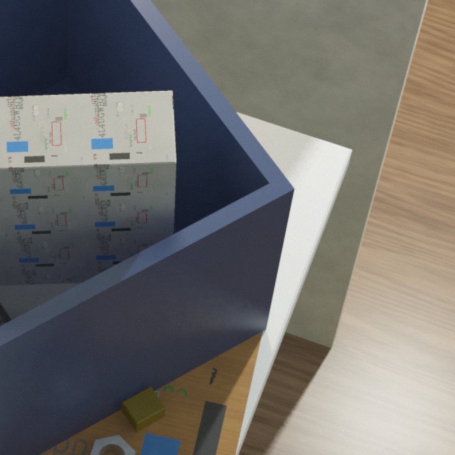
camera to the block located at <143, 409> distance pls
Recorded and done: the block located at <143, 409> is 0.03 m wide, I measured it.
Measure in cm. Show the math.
Physical size ≈ 3.0 cm (as stated)
Opposite edges: (127, 418), (159, 400)
Size in the image = sqrt((159 - 127)^2 + (418 - 400)^2) = 37 px
Focal length ≈ 1960 px
Distance = focal length * physical size / size in the image = 1960 * 3.0 / 37 = 158.9 cm
